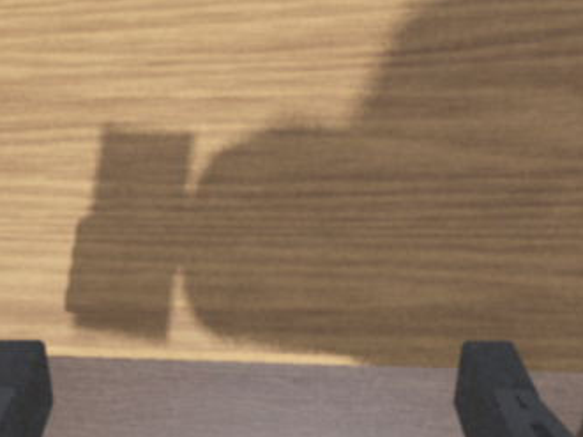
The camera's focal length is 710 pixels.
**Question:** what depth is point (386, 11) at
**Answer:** ~6.1 inches

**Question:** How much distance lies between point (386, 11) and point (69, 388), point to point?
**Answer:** ~32.7 inches

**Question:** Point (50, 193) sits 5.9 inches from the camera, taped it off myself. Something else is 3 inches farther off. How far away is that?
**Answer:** 8.9 inches

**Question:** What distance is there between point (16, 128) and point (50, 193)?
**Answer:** ~0.7 inches

